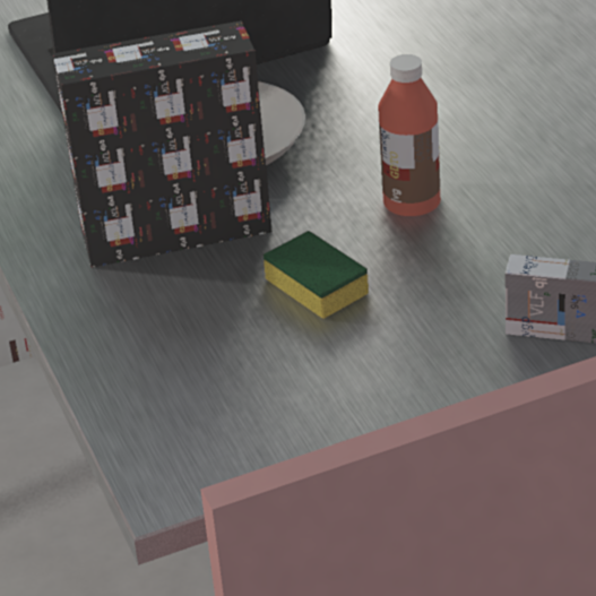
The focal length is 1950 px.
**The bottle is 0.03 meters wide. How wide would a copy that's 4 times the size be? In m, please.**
That comes to 0.12 meters.

